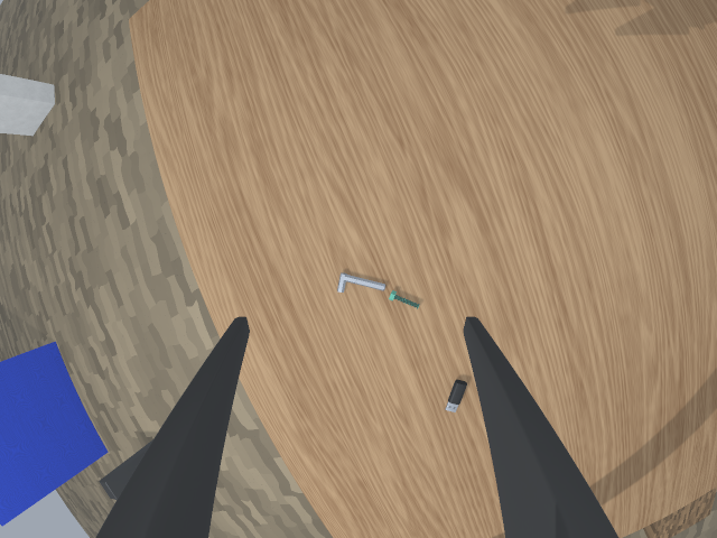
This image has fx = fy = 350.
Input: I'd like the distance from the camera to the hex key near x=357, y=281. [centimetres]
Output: 36.2 cm
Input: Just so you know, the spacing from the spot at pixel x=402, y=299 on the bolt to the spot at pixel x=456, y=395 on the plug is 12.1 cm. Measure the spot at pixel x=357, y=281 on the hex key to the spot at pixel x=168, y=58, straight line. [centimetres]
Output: 41.2 cm
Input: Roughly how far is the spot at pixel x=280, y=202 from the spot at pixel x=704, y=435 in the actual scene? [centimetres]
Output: 66.9 cm
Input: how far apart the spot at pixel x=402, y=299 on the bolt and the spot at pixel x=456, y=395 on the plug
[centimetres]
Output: 12.1 cm
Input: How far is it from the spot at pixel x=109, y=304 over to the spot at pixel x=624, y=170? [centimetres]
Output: 194.8 cm
